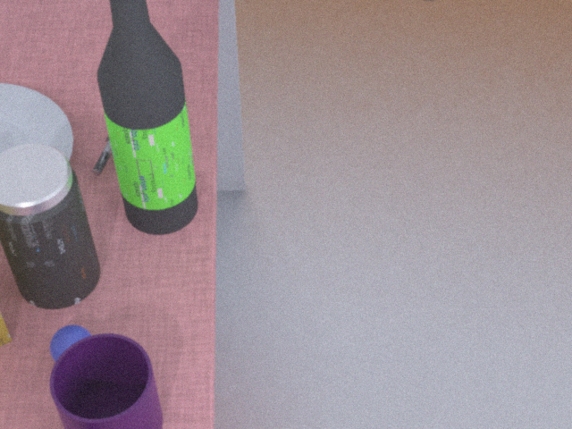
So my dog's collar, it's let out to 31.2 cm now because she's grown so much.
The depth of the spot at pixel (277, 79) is 223 cm.
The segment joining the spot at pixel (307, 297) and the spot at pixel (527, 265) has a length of 44.5 cm.
